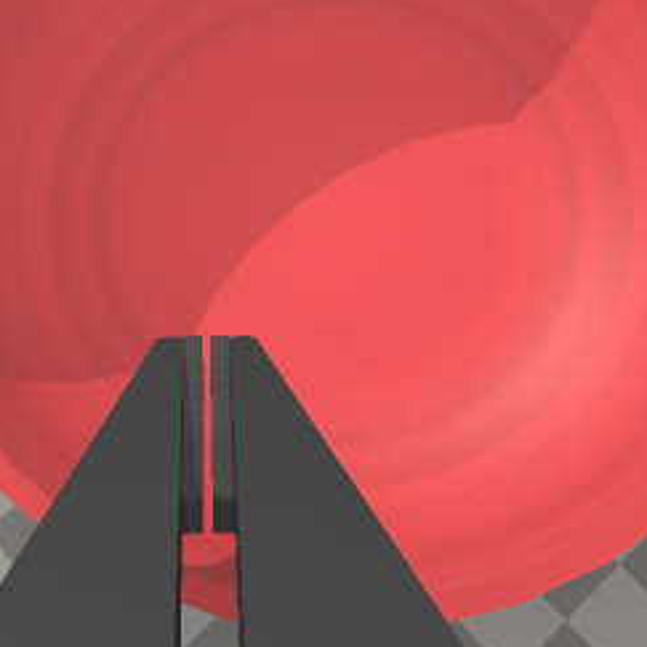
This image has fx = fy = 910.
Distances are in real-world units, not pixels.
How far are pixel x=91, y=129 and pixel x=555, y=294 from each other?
Approx. 7.5 cm.
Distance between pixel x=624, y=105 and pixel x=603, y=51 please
Approx. 0.9 cm.
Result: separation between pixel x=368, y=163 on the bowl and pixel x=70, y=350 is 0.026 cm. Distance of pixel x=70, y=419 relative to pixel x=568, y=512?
Approx. 6.3 cm.
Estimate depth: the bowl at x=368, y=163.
Approx. 14.3 cm.
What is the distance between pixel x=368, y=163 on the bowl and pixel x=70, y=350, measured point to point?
Roughly 5.4 cm. The 0.026 cm figure must have the wrong number or unit.
